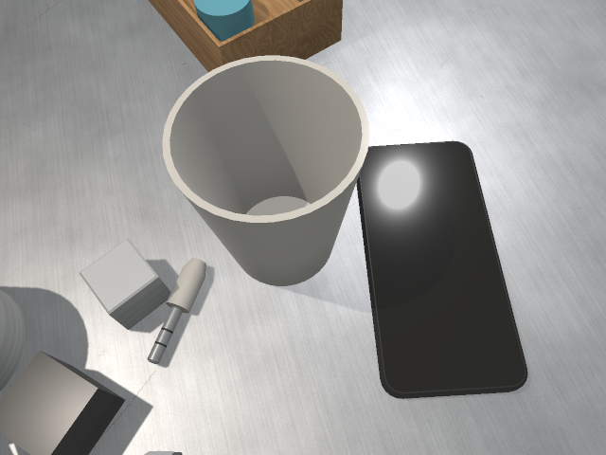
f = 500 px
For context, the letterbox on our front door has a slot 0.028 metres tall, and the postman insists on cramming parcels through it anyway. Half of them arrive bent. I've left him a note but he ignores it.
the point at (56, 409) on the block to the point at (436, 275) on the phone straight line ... 0.19 metres
